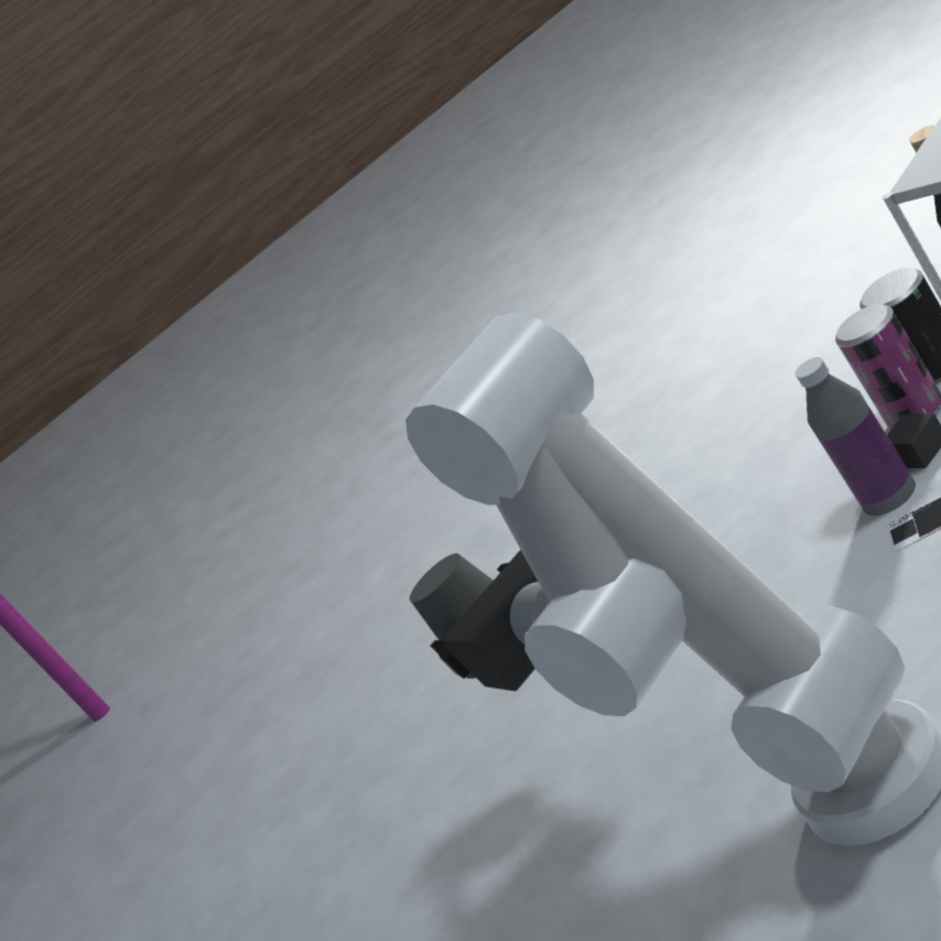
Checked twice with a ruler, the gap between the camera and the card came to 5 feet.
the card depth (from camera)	5 feet
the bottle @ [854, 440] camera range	5 feet
